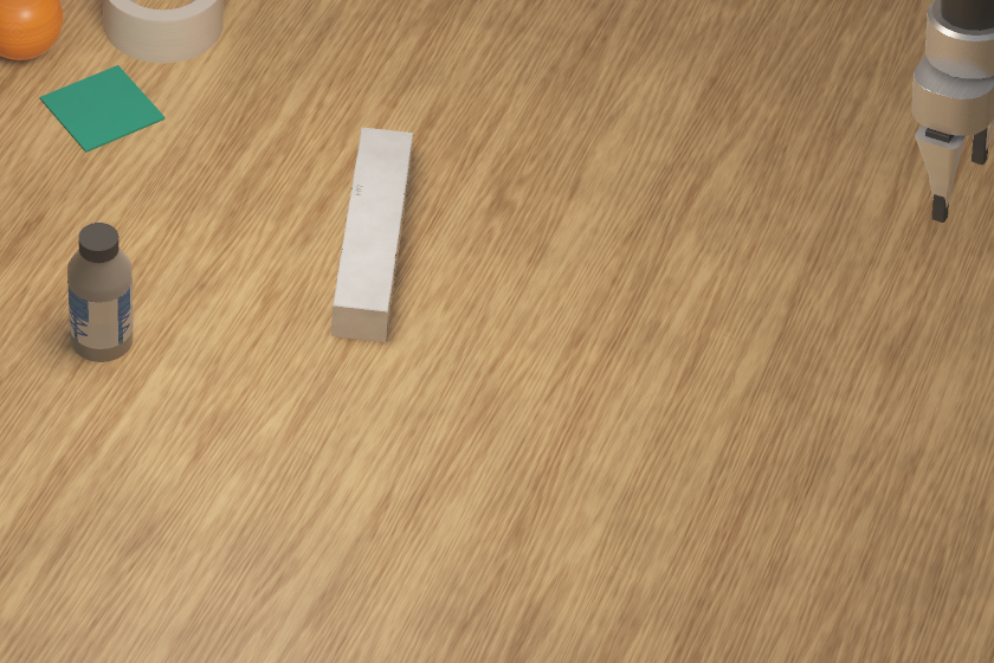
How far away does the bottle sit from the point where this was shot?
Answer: approximately 2.09 m
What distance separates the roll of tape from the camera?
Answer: approximately 2.36 m
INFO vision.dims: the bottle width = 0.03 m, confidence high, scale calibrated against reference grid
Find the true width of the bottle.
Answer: 0.03 m
